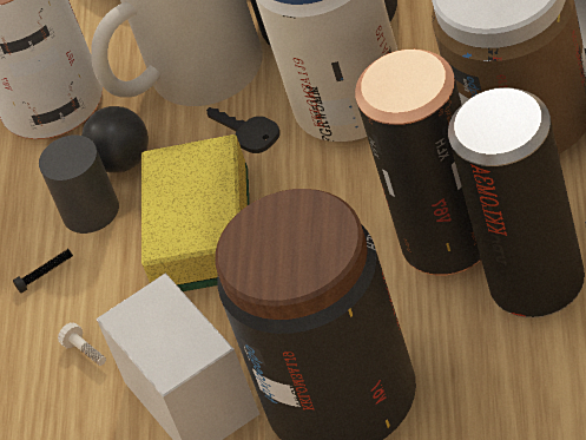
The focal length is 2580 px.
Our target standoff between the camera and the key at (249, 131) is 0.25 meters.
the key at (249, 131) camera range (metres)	1.53
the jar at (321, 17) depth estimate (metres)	1.43
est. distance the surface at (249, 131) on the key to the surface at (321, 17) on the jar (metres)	0.13
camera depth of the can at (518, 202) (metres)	1.32
